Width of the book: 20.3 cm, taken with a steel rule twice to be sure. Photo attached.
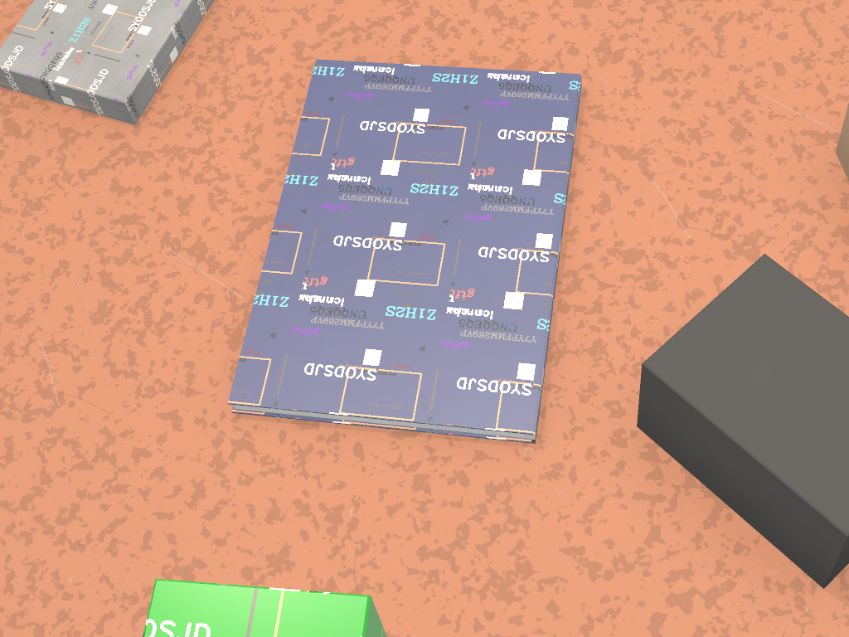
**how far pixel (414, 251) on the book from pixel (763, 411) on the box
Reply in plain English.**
27.7 cm

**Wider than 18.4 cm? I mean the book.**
yes

